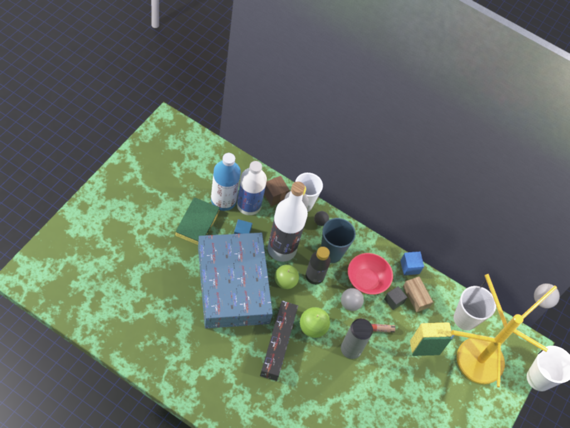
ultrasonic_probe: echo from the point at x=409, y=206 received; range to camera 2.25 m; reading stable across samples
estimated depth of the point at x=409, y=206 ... 2.25 m
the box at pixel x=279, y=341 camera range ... 1.69 m
